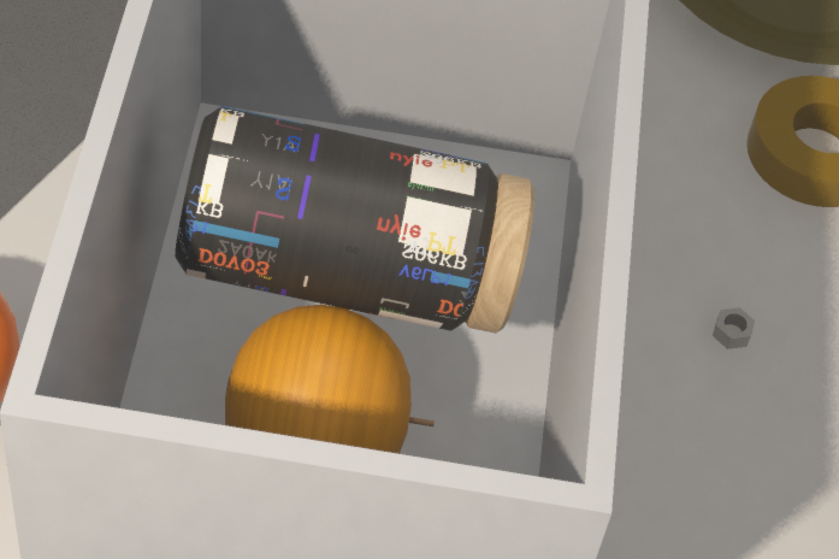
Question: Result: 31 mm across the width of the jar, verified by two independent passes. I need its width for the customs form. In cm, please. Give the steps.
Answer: Actual size = 3.1 cm, as given
So the width is 3.1 cm.
